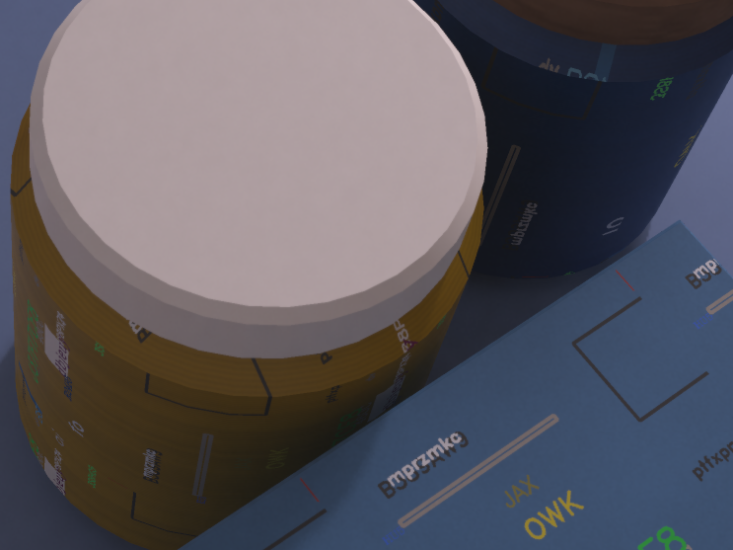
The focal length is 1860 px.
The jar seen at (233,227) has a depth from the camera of 0.28 m.
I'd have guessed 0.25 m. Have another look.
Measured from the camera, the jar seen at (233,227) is 0.28 m away.
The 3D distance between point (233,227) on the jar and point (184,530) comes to 0.081 m.
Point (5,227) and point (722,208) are 0.157 m apart.
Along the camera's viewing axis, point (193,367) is 0.288 m out.
